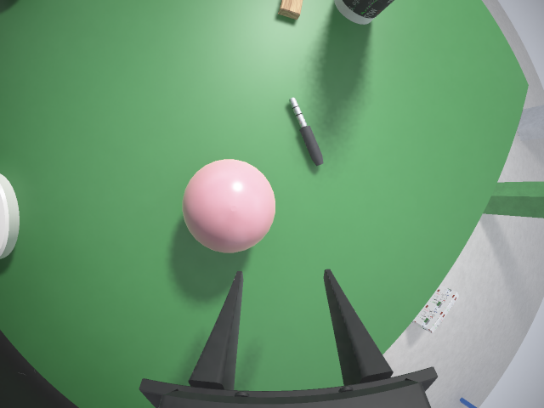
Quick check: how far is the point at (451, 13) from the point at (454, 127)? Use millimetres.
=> 256
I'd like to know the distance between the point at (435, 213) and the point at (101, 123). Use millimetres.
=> 376
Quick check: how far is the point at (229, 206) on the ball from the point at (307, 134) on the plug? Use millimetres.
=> 110
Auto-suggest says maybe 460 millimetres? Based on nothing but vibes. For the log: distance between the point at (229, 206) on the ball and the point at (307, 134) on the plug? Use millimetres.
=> 110
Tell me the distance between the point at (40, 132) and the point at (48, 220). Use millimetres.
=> 84
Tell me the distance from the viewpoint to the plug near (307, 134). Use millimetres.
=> 220
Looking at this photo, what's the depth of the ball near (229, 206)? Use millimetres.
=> 150
